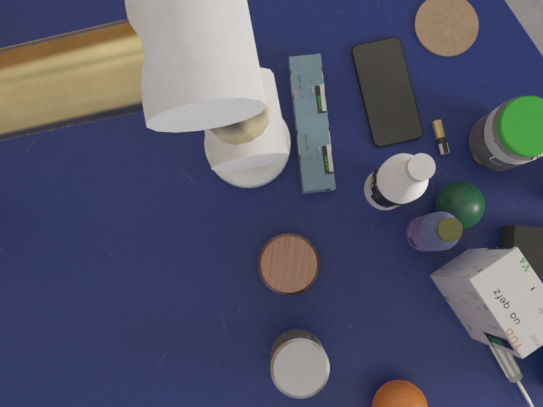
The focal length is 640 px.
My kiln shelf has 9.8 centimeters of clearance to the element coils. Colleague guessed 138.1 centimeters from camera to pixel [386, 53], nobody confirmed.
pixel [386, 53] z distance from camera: 93 centimeters
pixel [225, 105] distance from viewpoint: 46.4 centimeters
